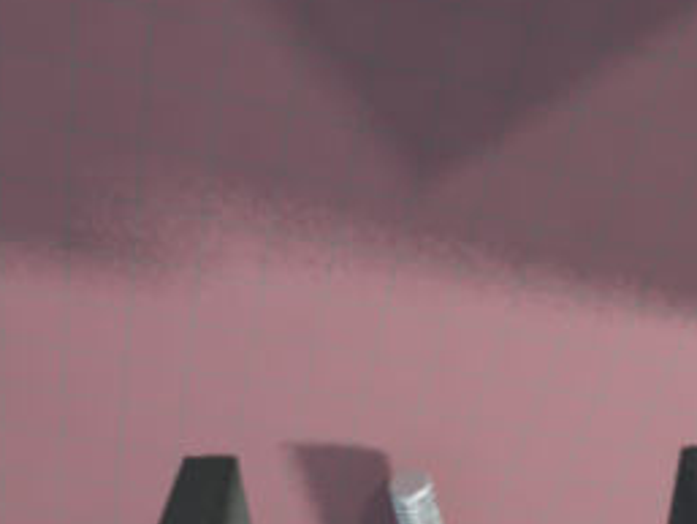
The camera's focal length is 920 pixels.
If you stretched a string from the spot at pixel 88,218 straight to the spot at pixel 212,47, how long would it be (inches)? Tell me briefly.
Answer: Roughly 1.8 inches.
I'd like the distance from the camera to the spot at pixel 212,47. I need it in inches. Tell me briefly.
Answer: Maybe 6.5 inches.
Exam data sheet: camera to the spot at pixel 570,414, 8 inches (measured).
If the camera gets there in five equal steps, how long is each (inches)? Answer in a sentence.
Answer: That would be 1.6 inches.
